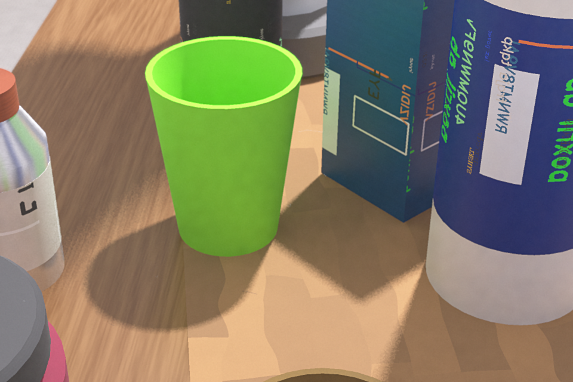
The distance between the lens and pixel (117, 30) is 71.1 centimetres.
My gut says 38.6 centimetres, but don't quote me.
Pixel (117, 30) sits 71.1 centimetres from the camera.
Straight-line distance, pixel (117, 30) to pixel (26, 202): 29.1 centimetres.
